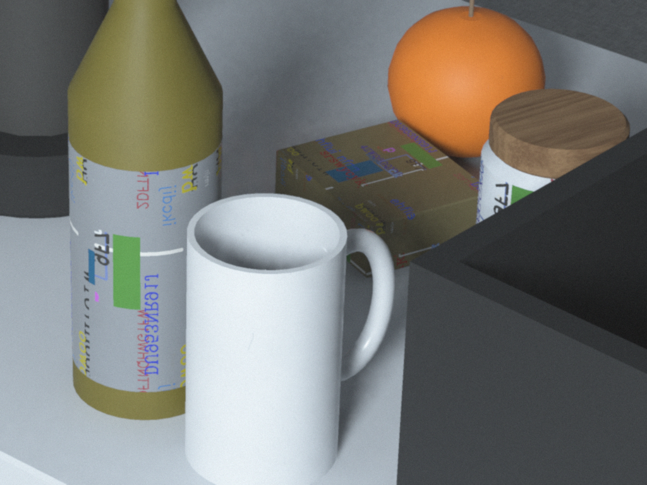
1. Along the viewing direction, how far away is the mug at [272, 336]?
104 cm
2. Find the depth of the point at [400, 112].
133 cm
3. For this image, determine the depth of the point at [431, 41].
131 cm
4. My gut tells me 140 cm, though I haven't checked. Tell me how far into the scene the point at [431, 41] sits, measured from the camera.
131 cm
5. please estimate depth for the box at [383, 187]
125 cm
